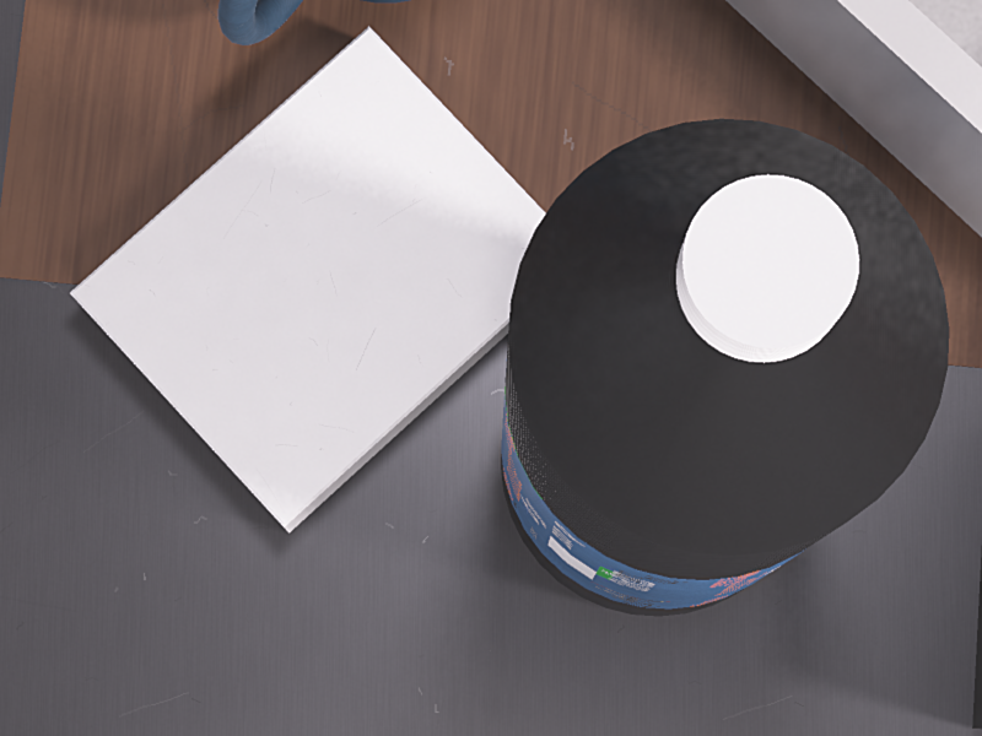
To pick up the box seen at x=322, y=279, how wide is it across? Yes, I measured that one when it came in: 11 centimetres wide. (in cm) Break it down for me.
Real size ≈ 11.0 cm (from the question)
Answer: 11.0 cm
